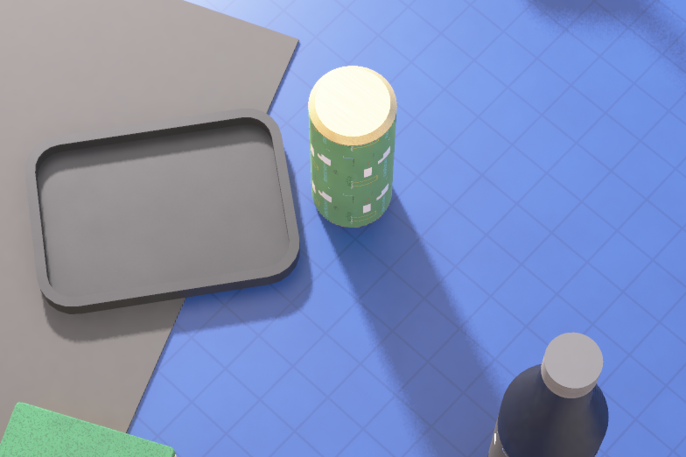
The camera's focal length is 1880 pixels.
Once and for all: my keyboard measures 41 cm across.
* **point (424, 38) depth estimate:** 129 cm
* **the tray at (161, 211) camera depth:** 123 cm
